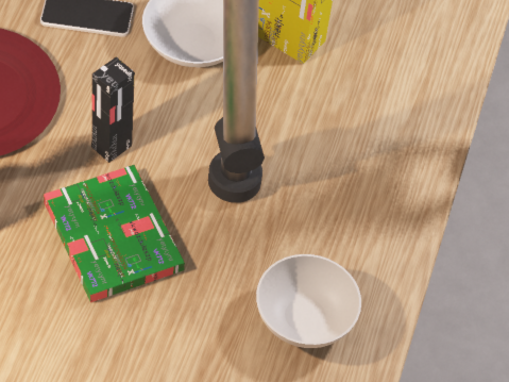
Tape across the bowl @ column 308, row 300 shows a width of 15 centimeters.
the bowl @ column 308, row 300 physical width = 15 centimeters.
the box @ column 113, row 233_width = 15 centimeters.
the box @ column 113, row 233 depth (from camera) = 261 centimeters.
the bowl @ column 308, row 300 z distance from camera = 257 centimeters.
